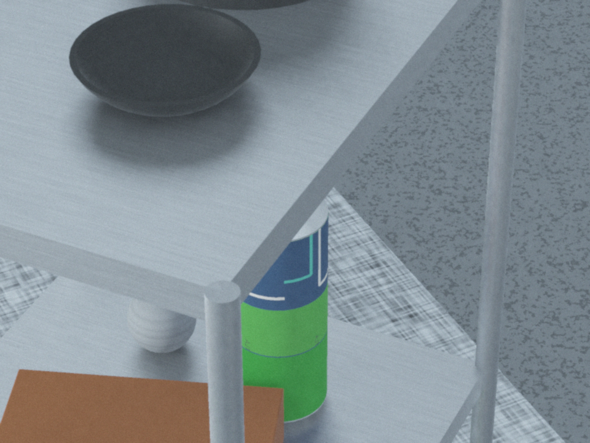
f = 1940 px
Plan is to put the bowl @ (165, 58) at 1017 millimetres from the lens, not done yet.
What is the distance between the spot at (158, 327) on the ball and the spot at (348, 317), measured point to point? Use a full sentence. The 3D distance between the spot at (158, 327) on the ball and the spot at (348, 317) comes to 532 millimetres.
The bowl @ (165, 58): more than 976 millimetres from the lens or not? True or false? false
